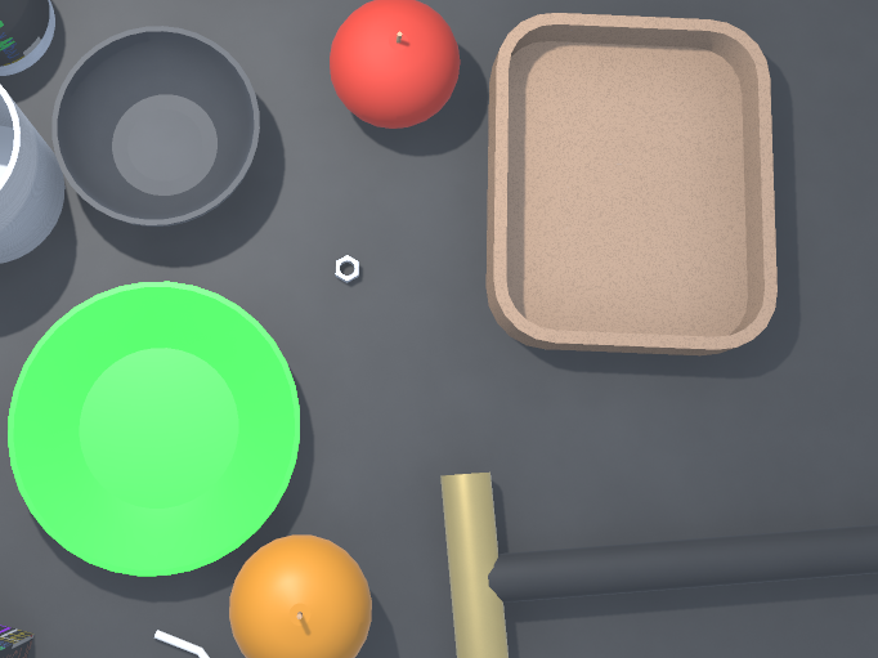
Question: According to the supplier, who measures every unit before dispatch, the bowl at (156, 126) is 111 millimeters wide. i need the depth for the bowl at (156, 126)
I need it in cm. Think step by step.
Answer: True span ≈ 11.1 cm (from the question)
Edge pixels: (64, 79), (246, 170)
Span in the image = √((246 - 64)² + (170 - 79)²) = 203 px
Focal length ≈ 1200 px
Distance = focal length · true span / span in the image = 1200 · 11.1 / 203 = 65.6 cm
